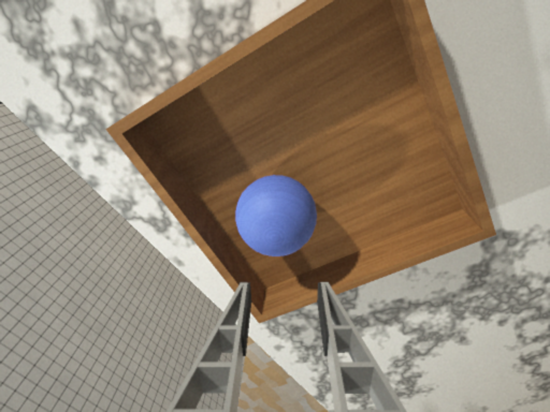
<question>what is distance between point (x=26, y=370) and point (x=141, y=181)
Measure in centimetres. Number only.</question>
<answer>41.5</answer>
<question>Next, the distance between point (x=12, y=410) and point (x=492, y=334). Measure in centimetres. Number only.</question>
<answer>58.7</answer>
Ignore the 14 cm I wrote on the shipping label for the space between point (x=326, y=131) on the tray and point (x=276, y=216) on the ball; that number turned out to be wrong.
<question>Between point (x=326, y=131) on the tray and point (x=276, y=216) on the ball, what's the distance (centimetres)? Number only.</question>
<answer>7.4</answer>
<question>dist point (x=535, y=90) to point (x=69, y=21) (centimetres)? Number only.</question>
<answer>30.4</answer>
